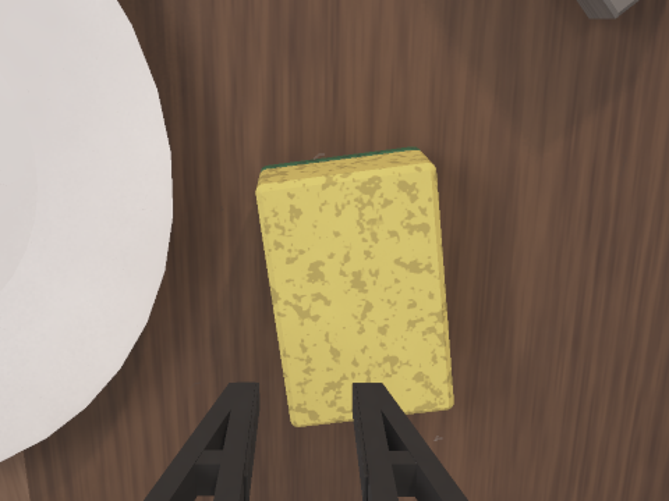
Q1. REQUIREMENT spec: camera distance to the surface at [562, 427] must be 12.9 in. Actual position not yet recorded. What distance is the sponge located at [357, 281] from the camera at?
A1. ~9.3 in

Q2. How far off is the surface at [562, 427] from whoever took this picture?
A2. ~11.6 in

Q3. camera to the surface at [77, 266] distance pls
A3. ~10 in

